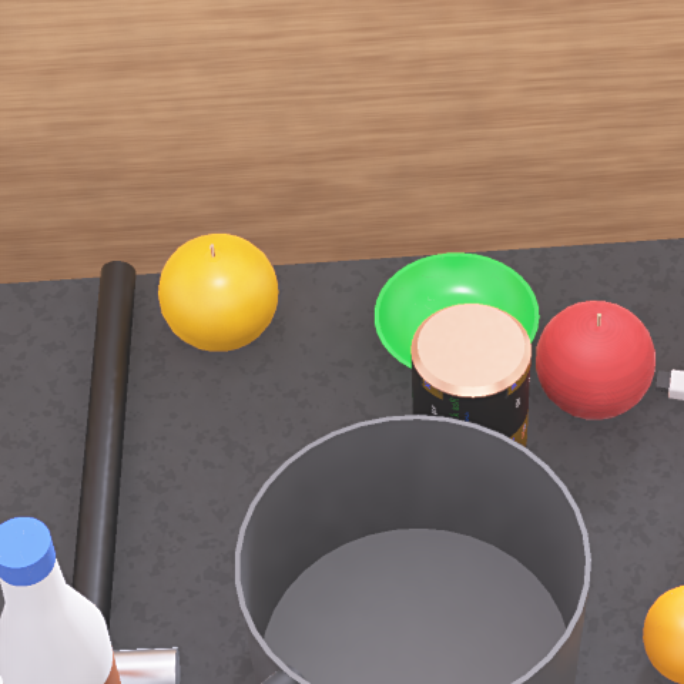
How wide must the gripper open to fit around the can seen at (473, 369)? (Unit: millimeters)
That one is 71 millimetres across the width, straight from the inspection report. 71 millimetres
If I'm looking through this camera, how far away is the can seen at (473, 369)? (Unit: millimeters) 1184 millimetres
